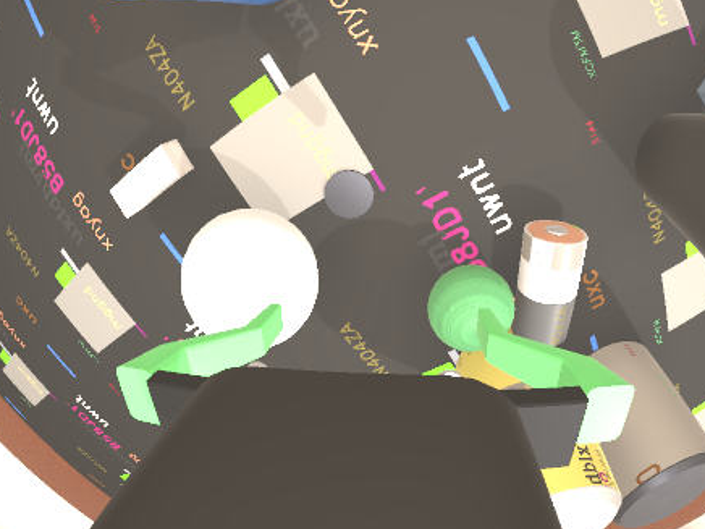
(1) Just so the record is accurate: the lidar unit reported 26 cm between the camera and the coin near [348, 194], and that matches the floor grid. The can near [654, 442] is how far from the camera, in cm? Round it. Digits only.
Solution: 20
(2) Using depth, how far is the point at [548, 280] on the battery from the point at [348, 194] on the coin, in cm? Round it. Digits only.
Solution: 14
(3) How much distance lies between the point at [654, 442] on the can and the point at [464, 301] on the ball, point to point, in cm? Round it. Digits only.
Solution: 18
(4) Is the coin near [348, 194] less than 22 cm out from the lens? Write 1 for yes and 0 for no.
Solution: 0
